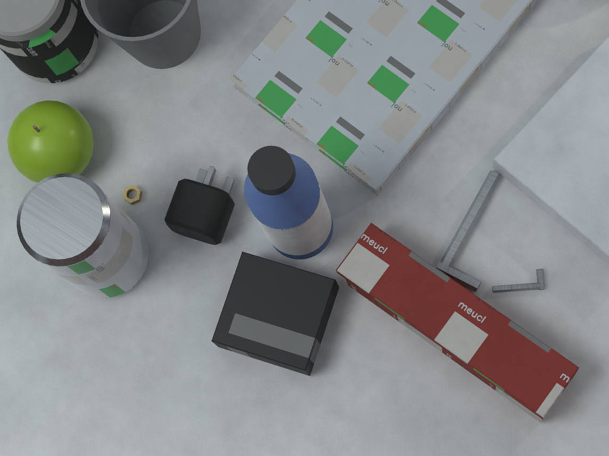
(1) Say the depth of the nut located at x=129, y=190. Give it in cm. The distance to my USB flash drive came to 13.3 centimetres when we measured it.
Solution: Its depth is about 103.3 centimetres.
